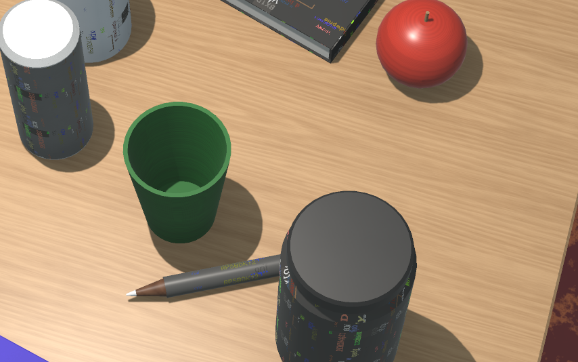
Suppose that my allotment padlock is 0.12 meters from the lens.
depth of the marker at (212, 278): 1.14 meters
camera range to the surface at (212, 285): 1.141 meters
